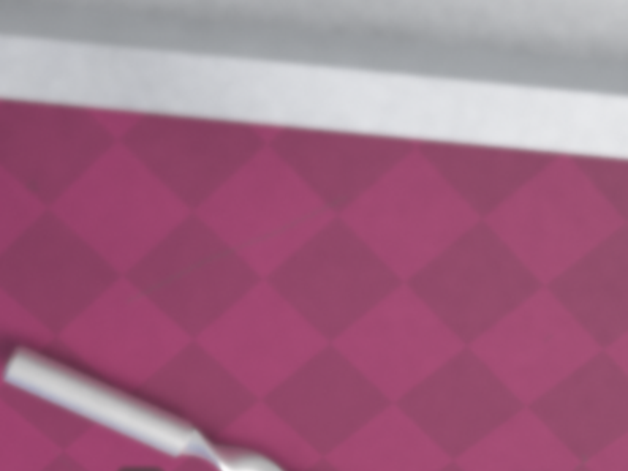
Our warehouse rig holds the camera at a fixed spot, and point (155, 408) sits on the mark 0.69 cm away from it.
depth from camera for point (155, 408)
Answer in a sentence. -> 0.69 cm can't be right. It looks like about 14 cm.
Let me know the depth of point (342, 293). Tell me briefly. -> About 13.7 cm from the camera.
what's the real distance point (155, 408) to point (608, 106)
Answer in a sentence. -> My estimate is 7.4 cm.
